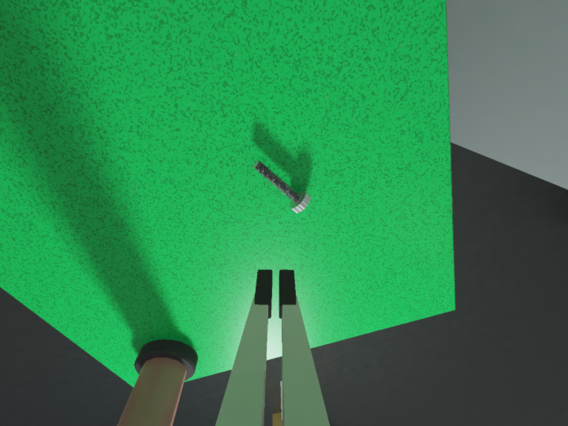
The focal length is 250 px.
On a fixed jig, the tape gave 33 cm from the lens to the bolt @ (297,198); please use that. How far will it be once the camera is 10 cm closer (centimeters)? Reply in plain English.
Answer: It works out to 23 cm.
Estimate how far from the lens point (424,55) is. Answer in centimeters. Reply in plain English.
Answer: Measured from the camera, point (424,55) is 27.5 cm away.
